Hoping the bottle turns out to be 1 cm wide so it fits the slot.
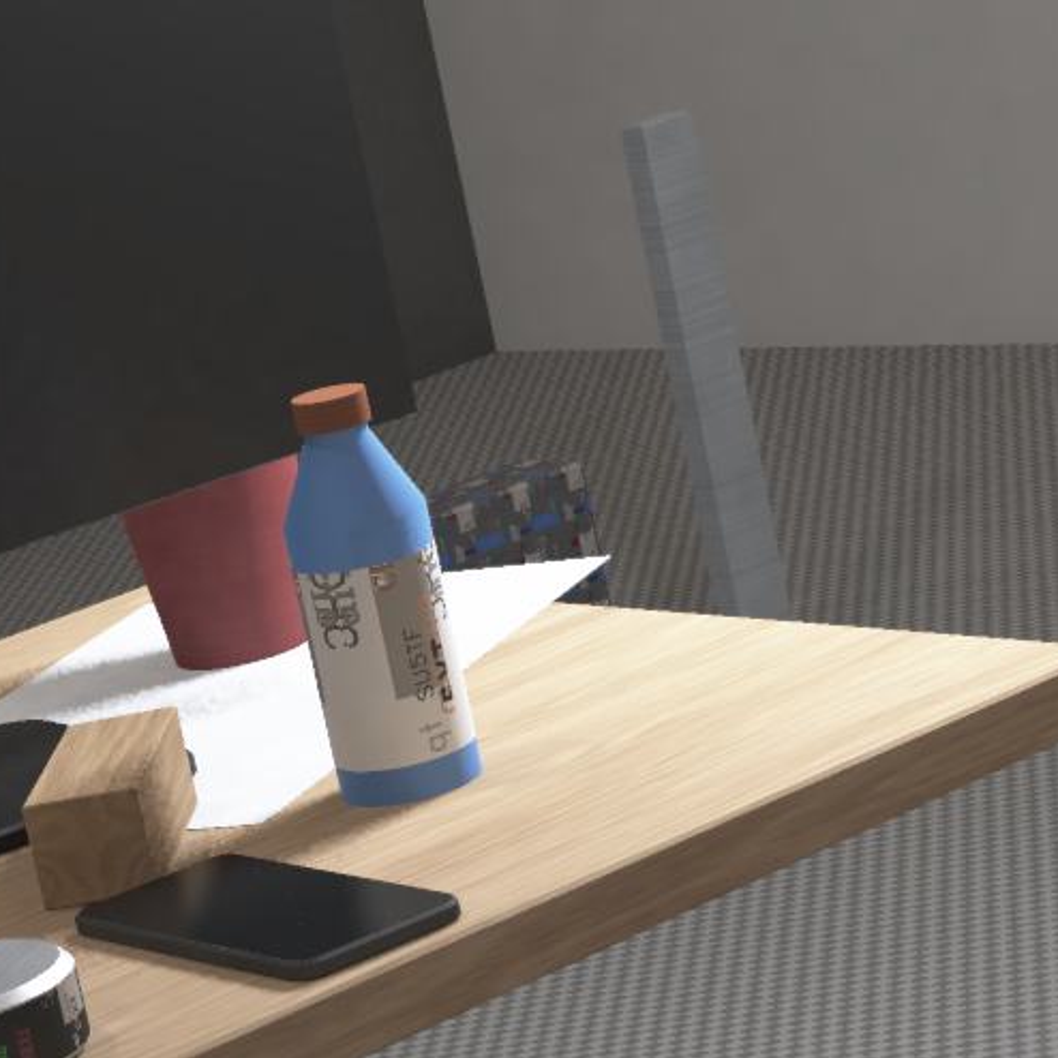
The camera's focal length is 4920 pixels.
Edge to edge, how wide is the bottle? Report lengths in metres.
0.06
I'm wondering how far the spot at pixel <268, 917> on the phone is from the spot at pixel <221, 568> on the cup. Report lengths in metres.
0.44
